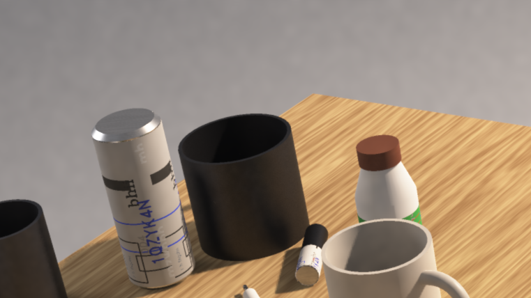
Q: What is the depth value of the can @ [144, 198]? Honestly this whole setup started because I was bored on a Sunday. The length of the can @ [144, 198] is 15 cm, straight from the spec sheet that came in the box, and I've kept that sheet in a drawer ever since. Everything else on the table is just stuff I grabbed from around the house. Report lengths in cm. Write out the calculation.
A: True size ≈ 15.0 cm (your figure)
Opposite edges: (122, 110), (166, 287)
Size in pixels = sqrt((166 - 122)^2 + (287 - 110)^2) = 182 px
Focal length ≈ 1570 px
Distance from the camera = focal length * true size / size in pixels = 1570 * 15.0 / 182 = 129.4 cm
